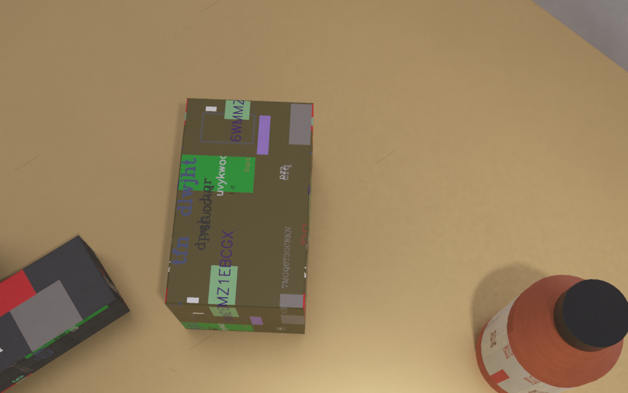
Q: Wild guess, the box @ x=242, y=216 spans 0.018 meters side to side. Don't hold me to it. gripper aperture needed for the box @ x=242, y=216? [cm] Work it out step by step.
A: Depth ~ 40.2 cm
Endpoints: (174, 212), (309, 218)
Size in the image = sqrt((309 - 174)**2 + (218 - 212)**2) = 135 px
Focal length ~ 760 px
Physical size = depth * size in the image / focal length = 40.2 * 135 / 760 = 7.1 cm
